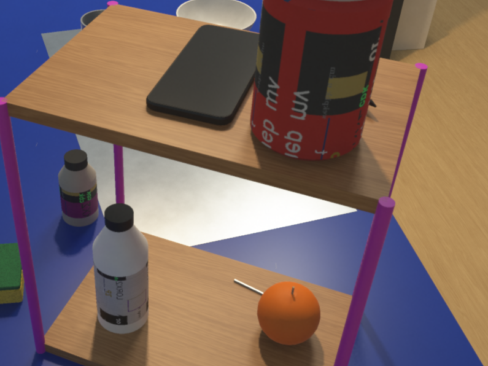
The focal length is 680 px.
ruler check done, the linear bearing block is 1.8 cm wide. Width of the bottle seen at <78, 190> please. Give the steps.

Depth ≈ 89.4 cm
Endpoints: (59, 189), (96, 186)
Apparent size = sqrt((96 - 59)^2 + (189 - 186)^2) = 37 px
Physical size = depth * apparent size / focal length = 89.4 * 37 / 680 = 4.9 cm
